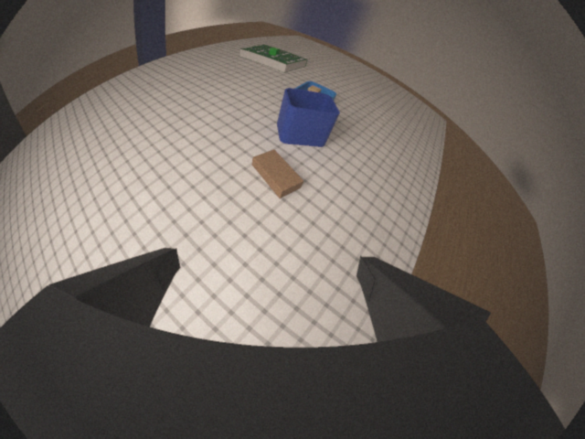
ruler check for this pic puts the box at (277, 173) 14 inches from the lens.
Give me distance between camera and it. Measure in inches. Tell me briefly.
According to the information above, 14 inches.
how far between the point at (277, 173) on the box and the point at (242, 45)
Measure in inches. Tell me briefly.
It comes to 33.7 inches.
